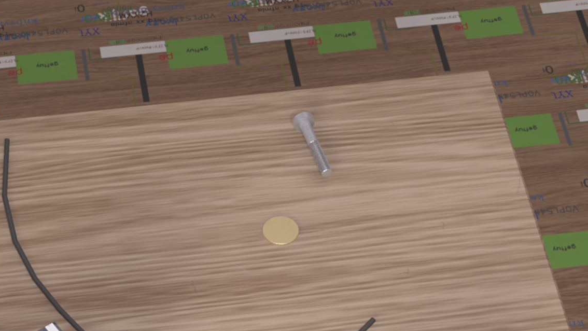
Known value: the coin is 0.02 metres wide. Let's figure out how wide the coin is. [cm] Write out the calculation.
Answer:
True size ≈ 2.0 cm, as given
So the width is 2.0 cm.
